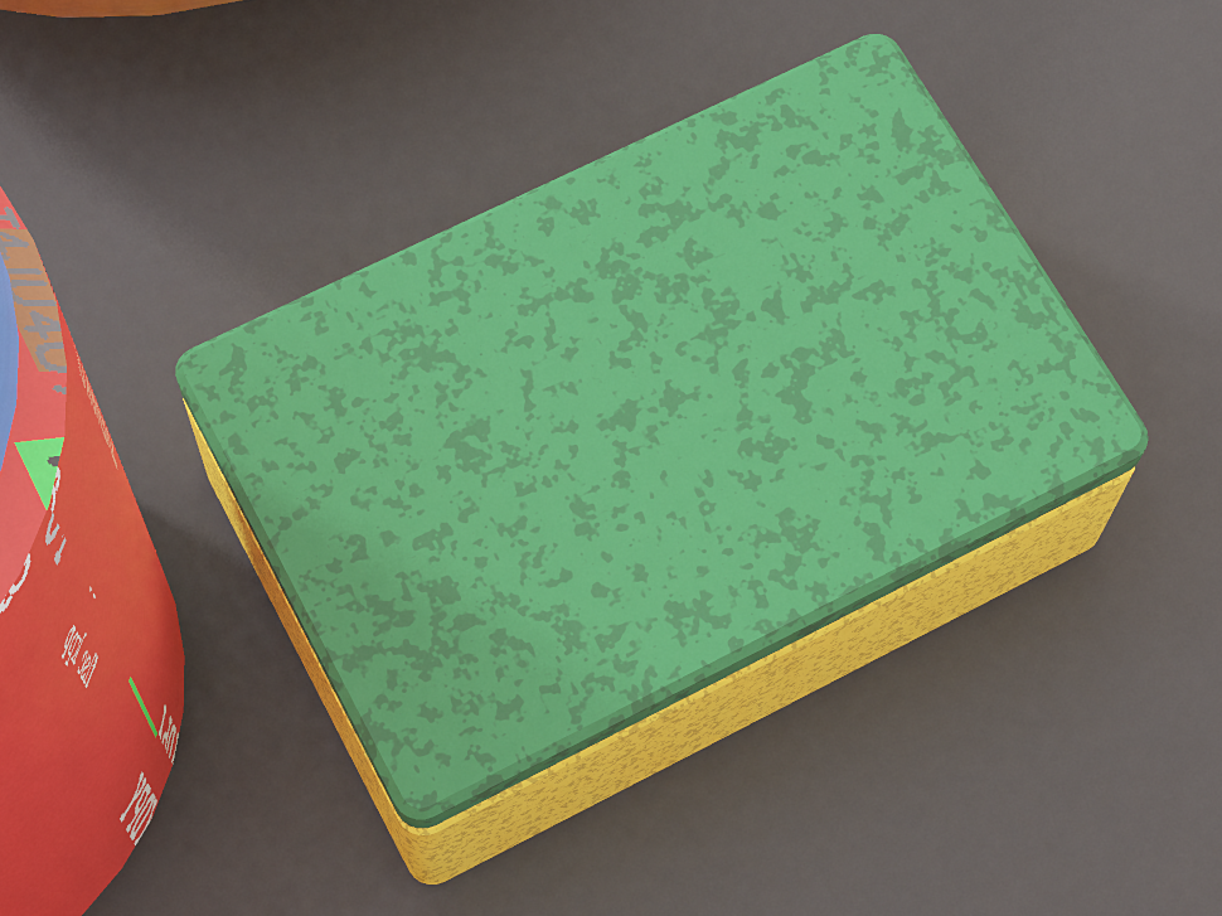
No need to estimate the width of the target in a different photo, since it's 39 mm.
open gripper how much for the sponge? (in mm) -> roughly 68 mm
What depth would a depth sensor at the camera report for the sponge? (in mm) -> roughly 316 mm
